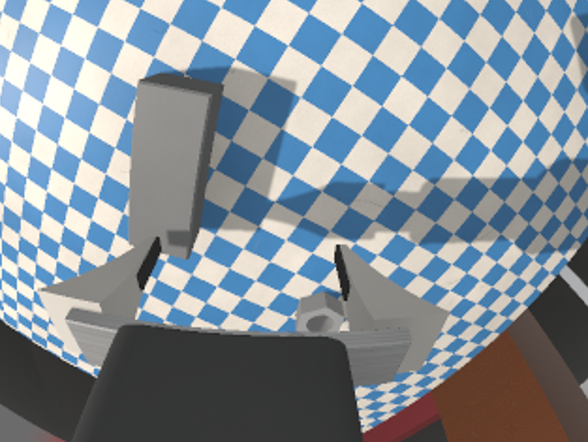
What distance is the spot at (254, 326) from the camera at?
about 210 mm
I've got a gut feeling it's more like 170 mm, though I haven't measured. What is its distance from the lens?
about 210 mm
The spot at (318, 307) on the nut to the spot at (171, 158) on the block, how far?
about 115 mm
